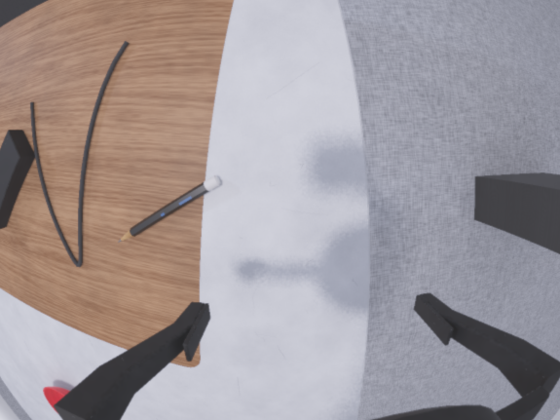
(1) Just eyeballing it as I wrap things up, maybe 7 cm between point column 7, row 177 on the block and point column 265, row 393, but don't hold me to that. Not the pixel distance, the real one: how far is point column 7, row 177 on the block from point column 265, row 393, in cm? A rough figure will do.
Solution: 37
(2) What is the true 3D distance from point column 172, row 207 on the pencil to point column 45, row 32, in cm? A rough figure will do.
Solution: 28
